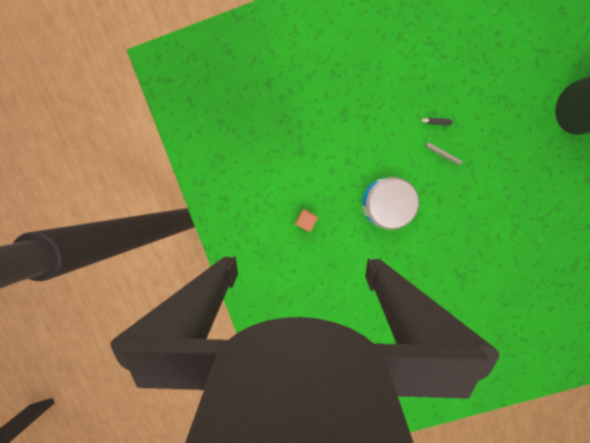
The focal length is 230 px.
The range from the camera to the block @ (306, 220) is 384 mm.
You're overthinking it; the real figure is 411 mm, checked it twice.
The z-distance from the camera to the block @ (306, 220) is 411 mm.
